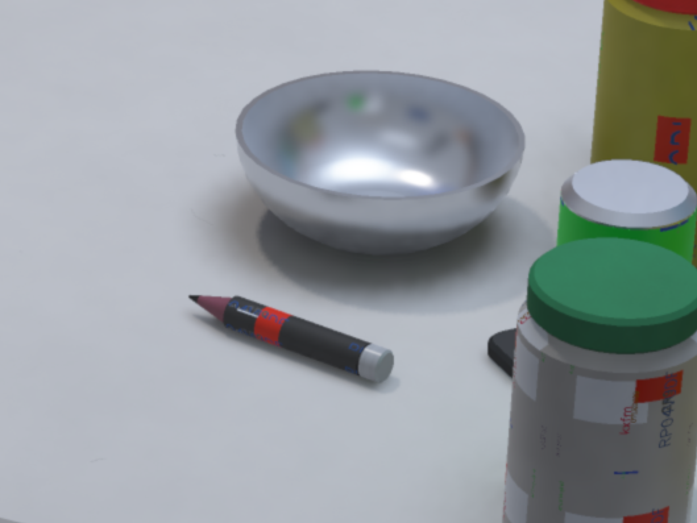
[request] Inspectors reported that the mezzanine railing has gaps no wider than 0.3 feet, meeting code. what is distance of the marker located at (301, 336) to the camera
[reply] 4.9 feet
